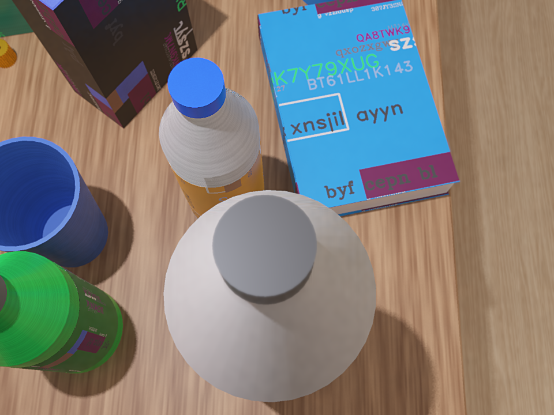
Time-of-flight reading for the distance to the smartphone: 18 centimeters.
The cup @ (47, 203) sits 47.7 centimeters from the camera.
